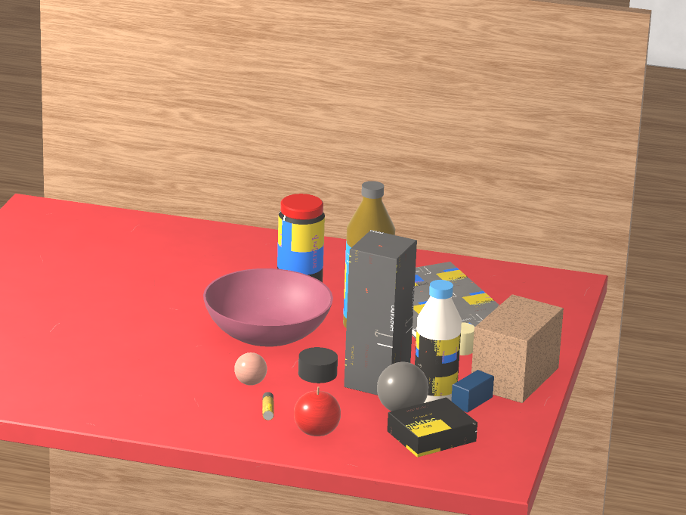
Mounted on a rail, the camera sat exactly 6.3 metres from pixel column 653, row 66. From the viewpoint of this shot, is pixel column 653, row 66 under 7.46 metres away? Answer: Yes.
